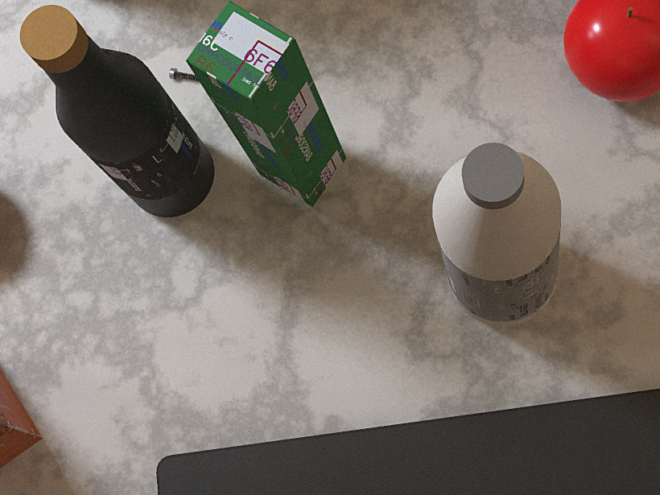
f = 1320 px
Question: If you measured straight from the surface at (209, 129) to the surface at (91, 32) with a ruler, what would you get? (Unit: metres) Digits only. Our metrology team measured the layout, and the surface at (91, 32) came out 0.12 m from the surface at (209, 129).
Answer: 0.12

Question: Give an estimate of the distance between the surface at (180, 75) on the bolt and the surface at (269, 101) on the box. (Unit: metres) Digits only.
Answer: 0.222

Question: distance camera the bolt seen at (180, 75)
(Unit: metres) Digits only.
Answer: 0.934

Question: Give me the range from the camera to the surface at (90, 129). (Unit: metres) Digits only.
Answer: 0.761

